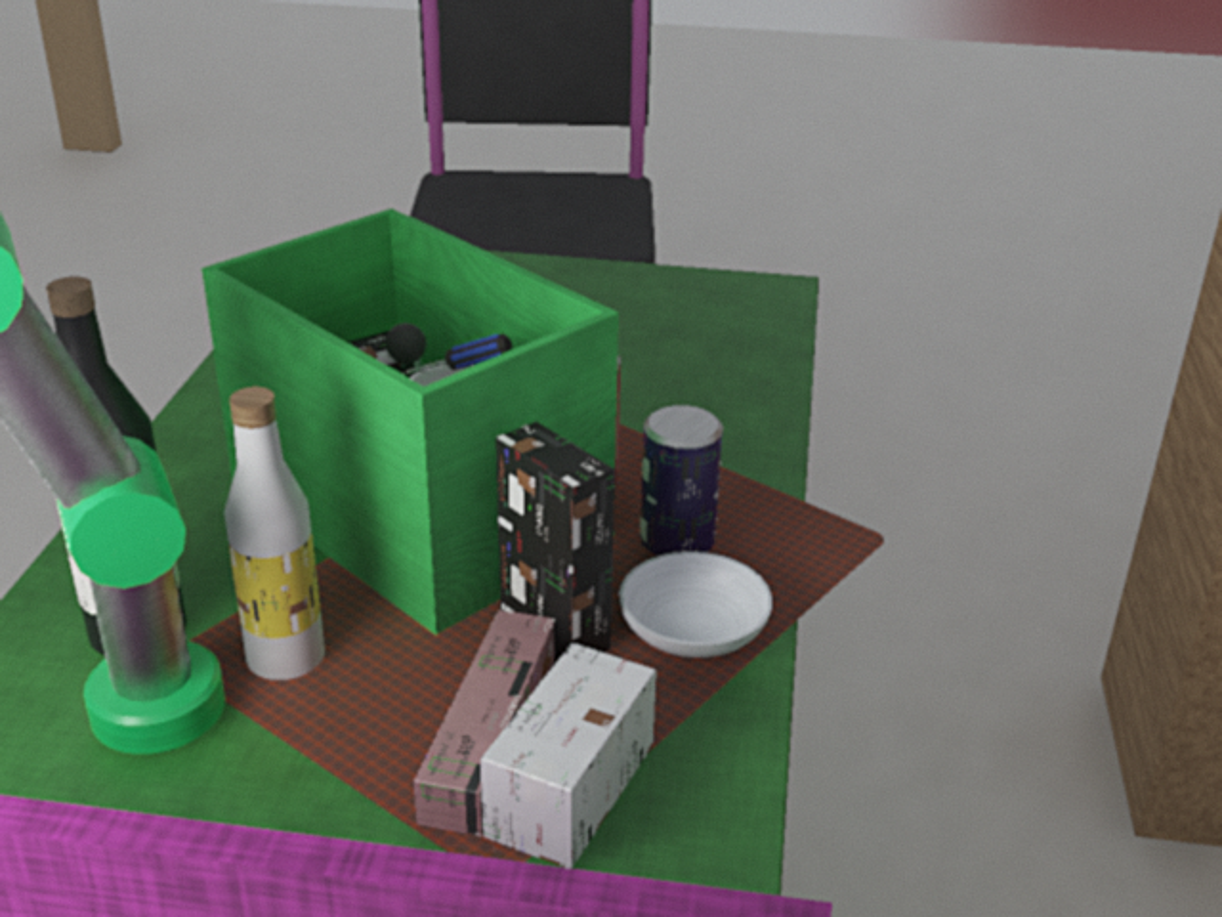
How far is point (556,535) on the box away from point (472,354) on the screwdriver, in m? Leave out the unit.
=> 0.18
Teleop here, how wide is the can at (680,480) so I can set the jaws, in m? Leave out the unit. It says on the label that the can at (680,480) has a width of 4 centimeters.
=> 0.04
